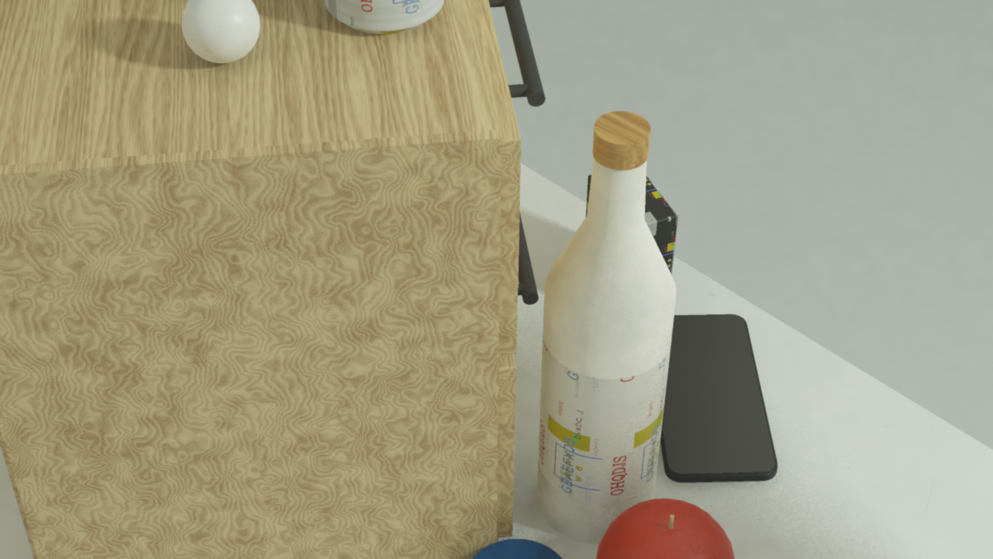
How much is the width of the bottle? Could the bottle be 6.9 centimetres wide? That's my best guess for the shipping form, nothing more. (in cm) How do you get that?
Distance ≈ 92.5 cm
Endpoints: (543, 322), (672, 332)
Size in pixels = sqrt((672 - 543)^2 + (332 - 322)^2) = 129 px
Focal length ≈ 1610 px
True size = distance * size in pixels / focal length = 92.5 * 129 / 1610 = 7.4 cm
